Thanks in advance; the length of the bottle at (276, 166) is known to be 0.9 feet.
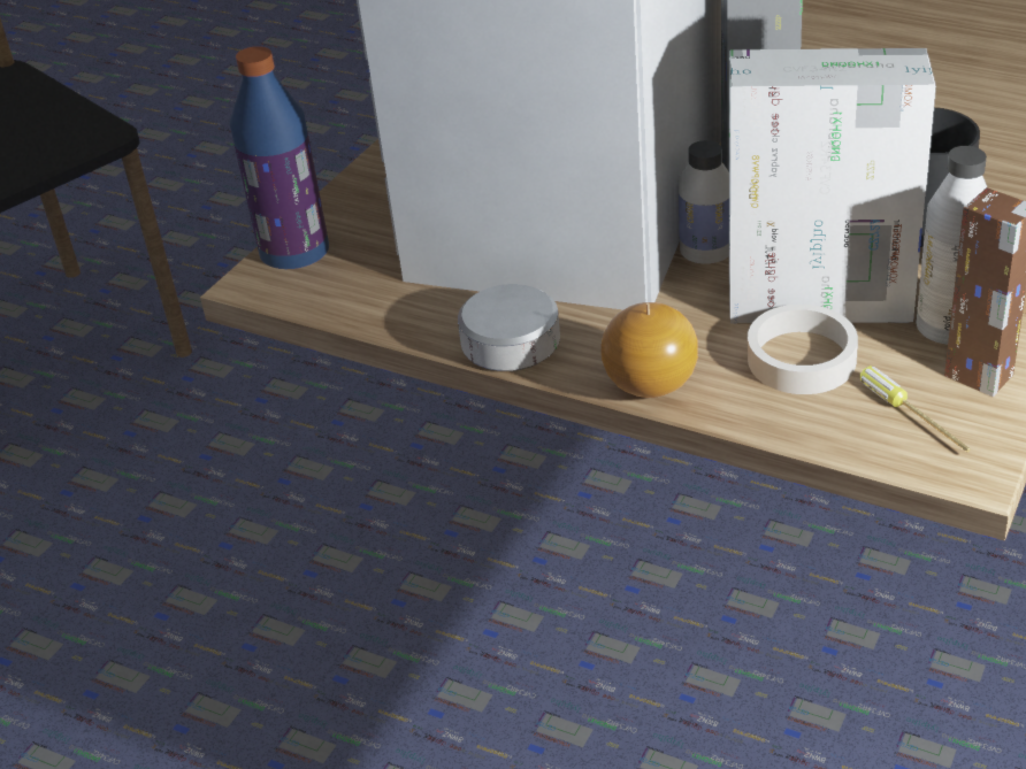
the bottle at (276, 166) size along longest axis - 0.9 feet
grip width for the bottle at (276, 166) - 0.3 feet
